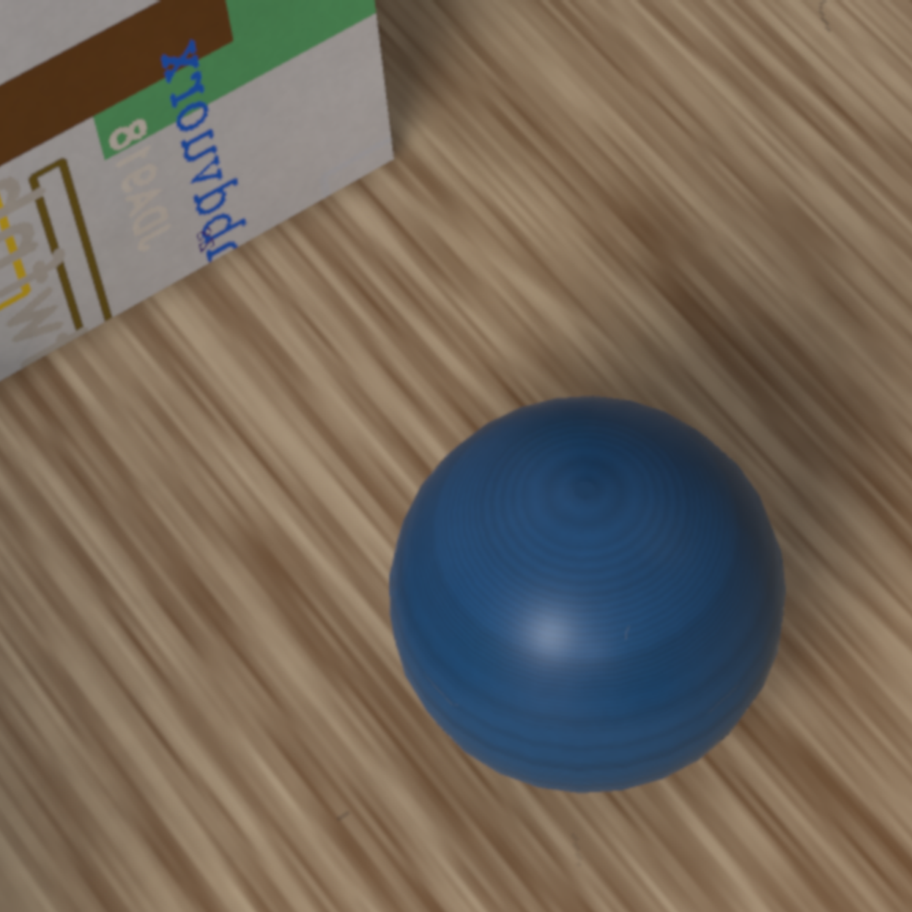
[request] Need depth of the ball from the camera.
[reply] 207 mm
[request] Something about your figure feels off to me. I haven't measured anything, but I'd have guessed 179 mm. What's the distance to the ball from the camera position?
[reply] 207 mm
